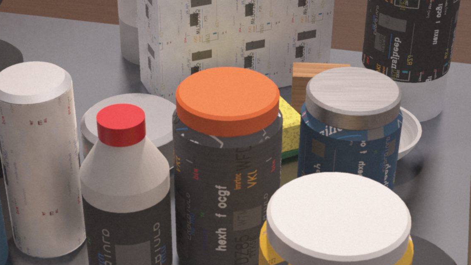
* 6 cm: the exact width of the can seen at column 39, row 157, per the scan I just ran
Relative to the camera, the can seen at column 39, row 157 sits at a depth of 69 cm.
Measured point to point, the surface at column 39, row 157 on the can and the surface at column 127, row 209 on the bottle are 9 cm apart.
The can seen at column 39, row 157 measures 6 cm across.
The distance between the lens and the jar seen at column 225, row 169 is 66 cm.
